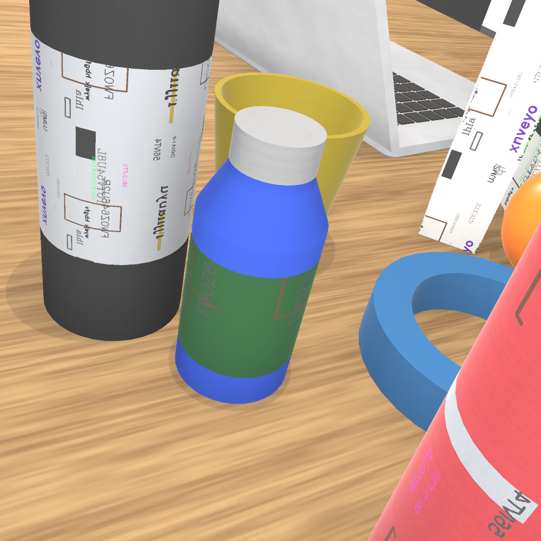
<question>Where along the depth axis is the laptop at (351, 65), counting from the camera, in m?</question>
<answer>0.412 m</answer>
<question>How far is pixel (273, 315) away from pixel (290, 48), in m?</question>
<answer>0.327 m</answer>
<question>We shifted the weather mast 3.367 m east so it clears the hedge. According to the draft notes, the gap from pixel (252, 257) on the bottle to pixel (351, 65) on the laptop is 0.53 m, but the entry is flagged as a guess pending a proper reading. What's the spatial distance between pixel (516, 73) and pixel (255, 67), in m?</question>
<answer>0.3 m</answer>
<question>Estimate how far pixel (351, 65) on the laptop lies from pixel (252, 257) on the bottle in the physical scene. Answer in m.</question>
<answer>0.268 m</answer>
